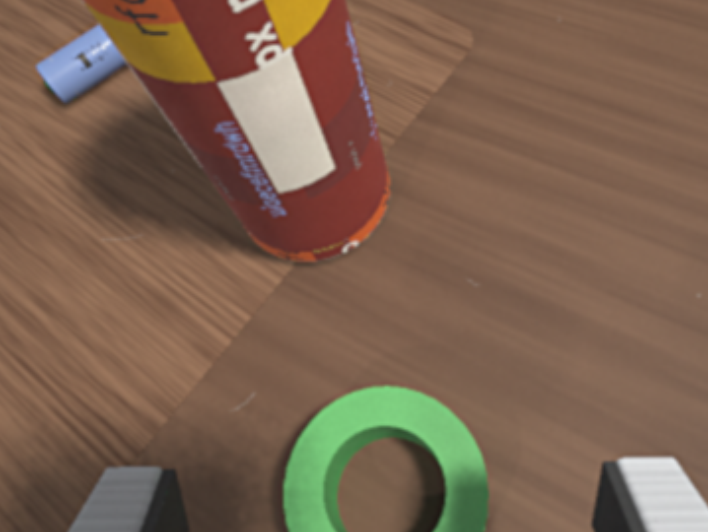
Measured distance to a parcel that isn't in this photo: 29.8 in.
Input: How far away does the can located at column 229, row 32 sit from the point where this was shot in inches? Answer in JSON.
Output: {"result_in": 4.9}
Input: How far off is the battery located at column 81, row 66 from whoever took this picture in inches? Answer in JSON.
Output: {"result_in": 10.2}
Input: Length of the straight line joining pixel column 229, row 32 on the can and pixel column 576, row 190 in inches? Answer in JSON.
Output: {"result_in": 5.3}
